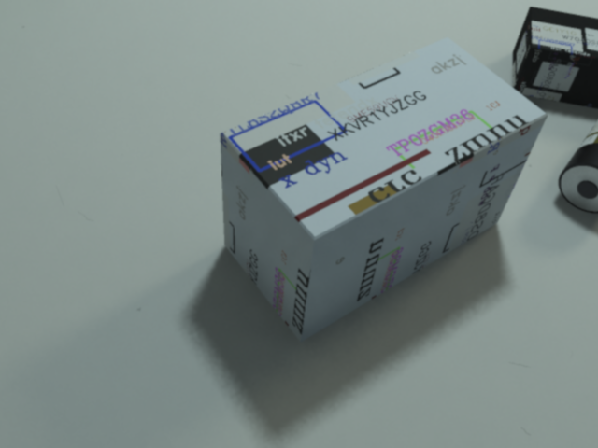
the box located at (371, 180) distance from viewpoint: 26.8cm
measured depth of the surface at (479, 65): 31.8cm
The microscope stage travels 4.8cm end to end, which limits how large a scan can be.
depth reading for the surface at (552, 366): 30.9cm
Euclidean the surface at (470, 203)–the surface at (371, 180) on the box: 7.3cm
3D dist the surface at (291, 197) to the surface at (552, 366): 15.1cm
